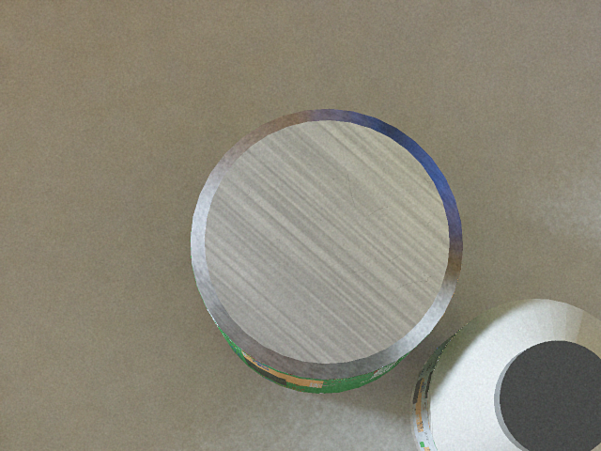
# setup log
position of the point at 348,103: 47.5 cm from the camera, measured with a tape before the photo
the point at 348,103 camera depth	47.5 cm
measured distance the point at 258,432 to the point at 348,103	9.2 cm
